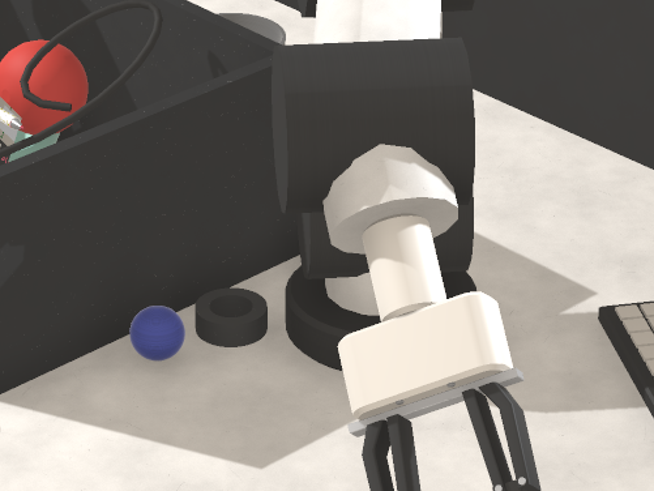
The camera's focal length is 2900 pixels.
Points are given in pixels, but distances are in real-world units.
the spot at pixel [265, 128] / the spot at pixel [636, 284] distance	0.3 m
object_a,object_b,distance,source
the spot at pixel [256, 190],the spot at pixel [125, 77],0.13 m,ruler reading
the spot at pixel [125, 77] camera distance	2.2 m
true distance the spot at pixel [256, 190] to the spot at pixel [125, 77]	0.13 m
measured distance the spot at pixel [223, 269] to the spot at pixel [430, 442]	0.26 m
